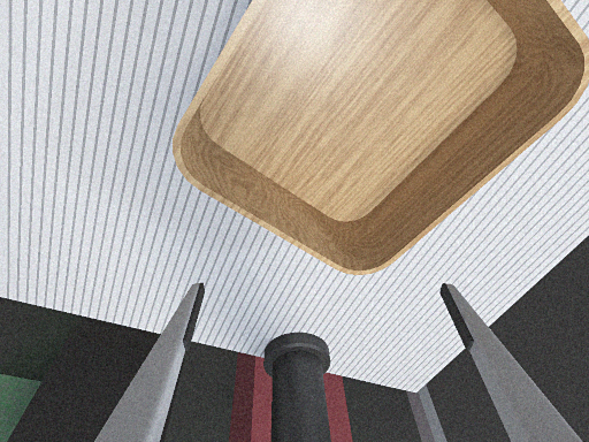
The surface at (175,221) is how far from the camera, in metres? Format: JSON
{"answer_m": 0.364}
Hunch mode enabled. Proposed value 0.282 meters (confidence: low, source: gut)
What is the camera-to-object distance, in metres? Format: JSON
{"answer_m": 0.364}
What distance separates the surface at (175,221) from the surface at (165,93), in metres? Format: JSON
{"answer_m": 0.127}
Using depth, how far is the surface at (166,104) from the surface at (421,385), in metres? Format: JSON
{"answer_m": 0.527}
